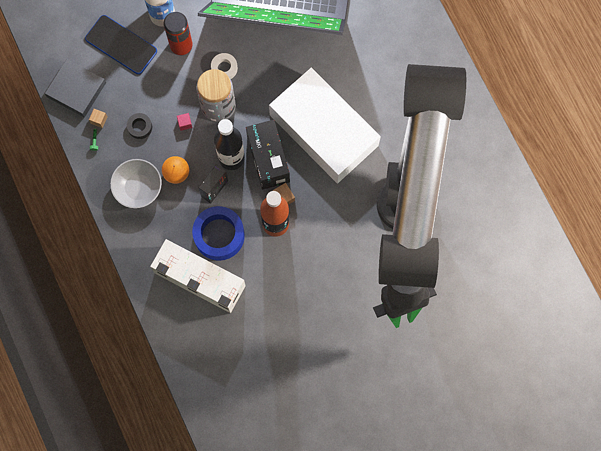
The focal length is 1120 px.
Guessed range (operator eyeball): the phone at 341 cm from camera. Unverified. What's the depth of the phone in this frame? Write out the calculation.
Physical span ~ 7.8 cm
Edges: (112, 58), (130, 30)
Span in pixels = sqrt((130 - 112)**2 + (58 - 30)**2) = 33 px
Distance from the camera = focal length * physical span / span in pixels = 1120 * 7.8 / 33 = 264.7 cm
